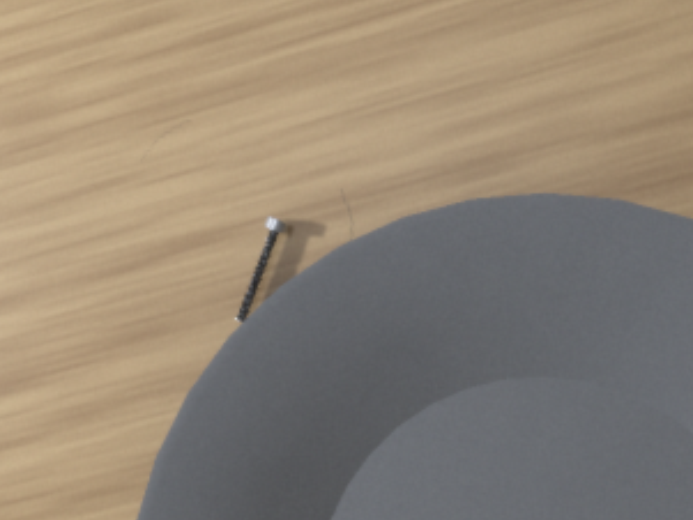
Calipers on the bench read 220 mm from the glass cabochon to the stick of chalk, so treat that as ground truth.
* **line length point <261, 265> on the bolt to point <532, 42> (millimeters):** 86
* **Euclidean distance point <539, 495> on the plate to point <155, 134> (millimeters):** 134
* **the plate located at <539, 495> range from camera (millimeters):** 255
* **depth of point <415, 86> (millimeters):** 278
